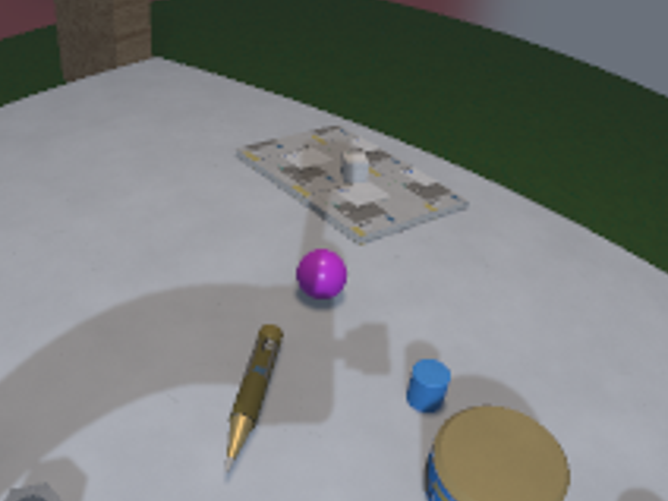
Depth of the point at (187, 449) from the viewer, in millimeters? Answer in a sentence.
The camera is 346 mm from the point at (187, 449).
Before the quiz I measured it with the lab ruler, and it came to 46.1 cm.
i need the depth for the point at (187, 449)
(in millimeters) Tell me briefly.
461 mm.
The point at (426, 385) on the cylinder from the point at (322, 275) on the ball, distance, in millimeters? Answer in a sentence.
I get 163 mm.
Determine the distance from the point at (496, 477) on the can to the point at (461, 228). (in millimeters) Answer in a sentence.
I get 429 mm.
